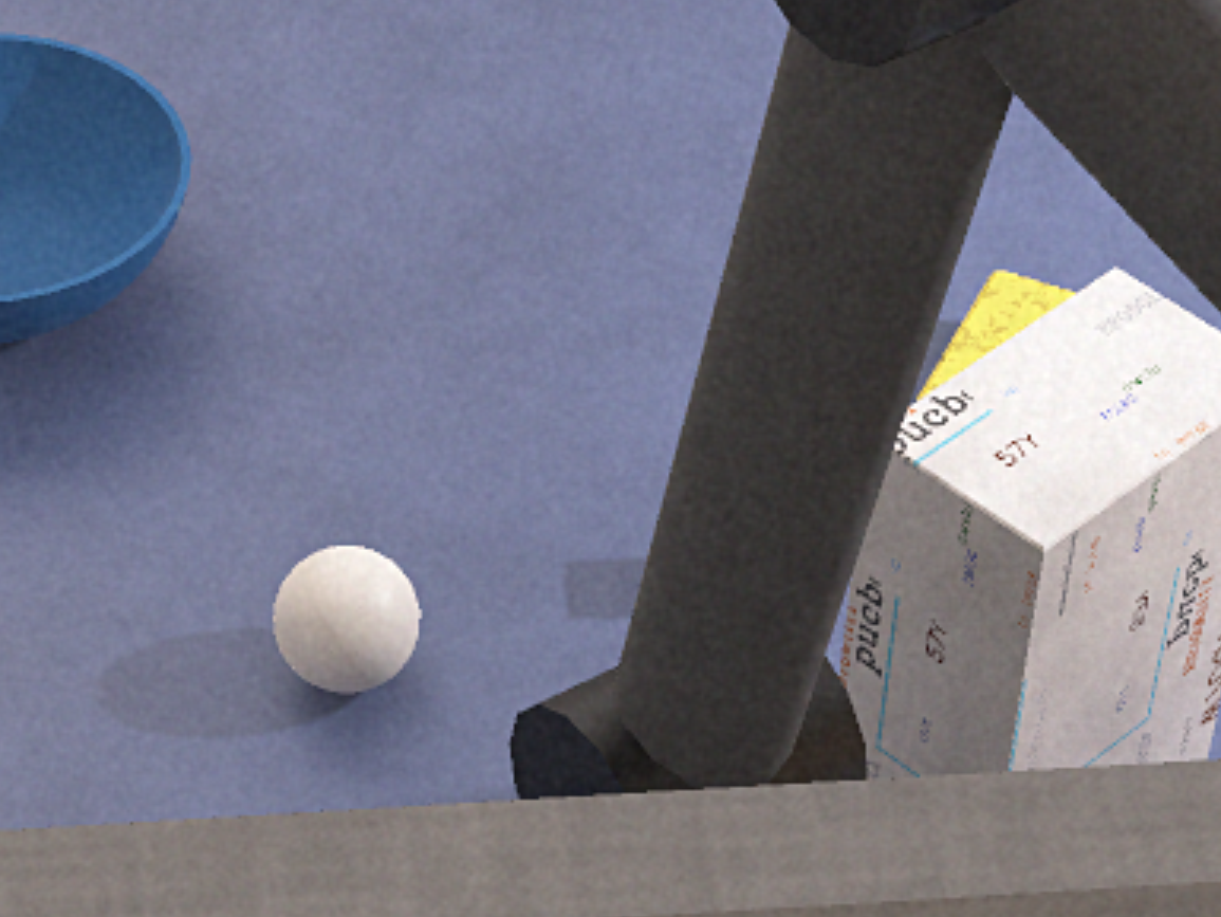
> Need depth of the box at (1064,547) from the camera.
about 1044 millimeters
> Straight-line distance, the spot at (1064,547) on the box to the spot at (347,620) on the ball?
about 241 millimeters
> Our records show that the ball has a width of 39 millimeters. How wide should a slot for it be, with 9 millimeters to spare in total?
48 millimeters
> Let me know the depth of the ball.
about 1135 millimeters
